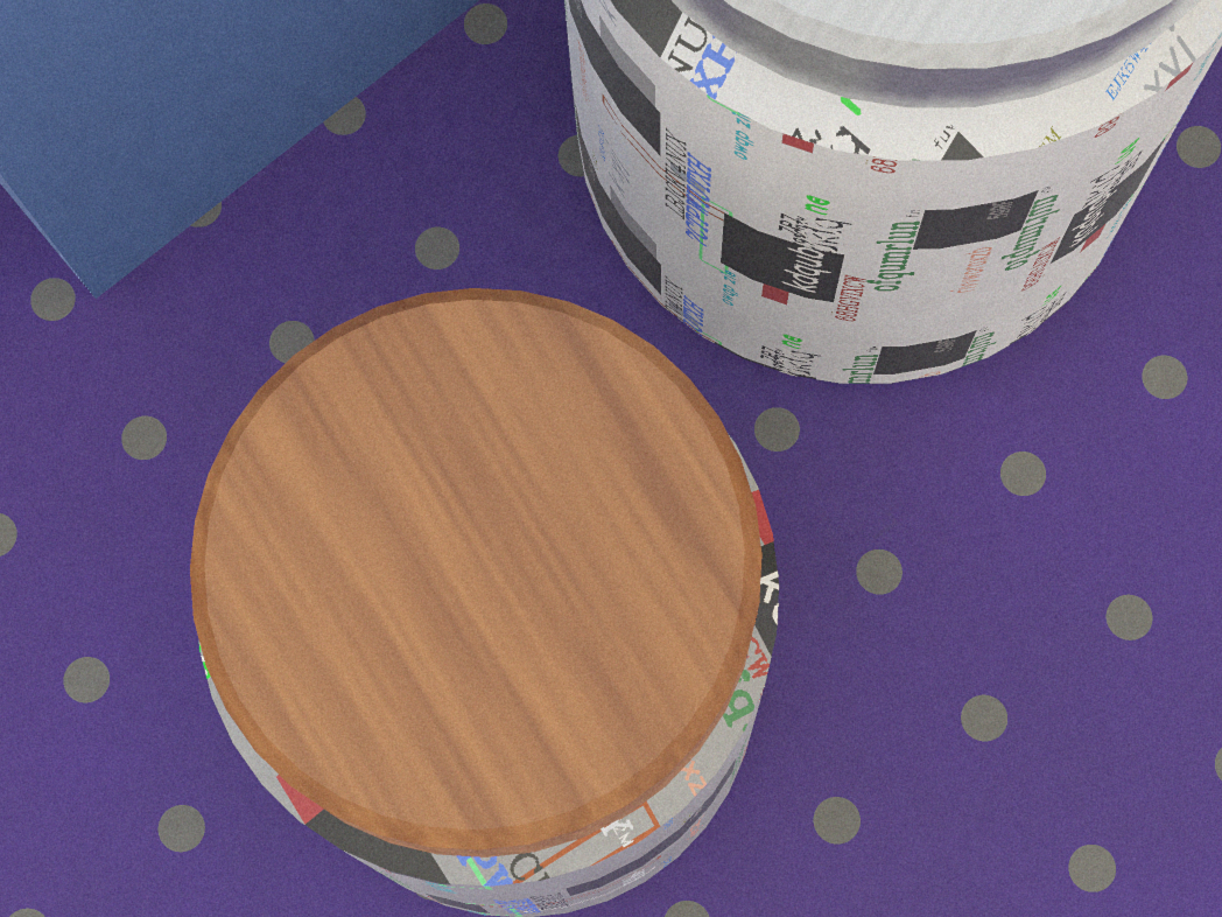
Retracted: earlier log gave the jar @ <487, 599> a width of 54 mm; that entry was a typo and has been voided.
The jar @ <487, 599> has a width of 68 mm.
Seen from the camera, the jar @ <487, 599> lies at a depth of 264 mm.
